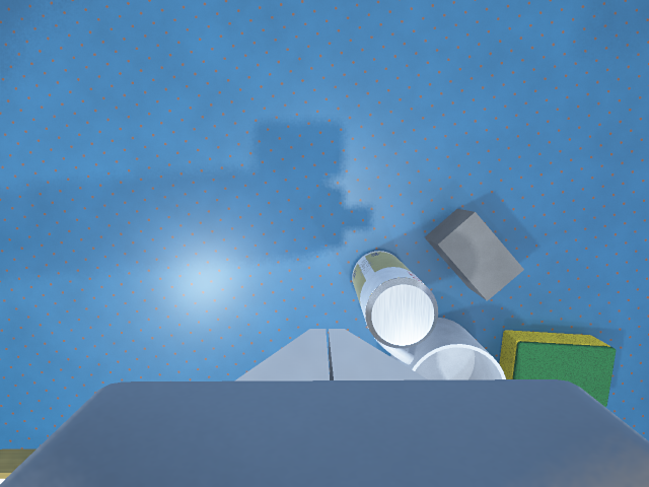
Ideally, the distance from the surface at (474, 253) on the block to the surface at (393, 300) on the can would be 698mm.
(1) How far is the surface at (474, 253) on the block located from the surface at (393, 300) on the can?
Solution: About 121mm.
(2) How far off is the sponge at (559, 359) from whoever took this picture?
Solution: About 417mm.
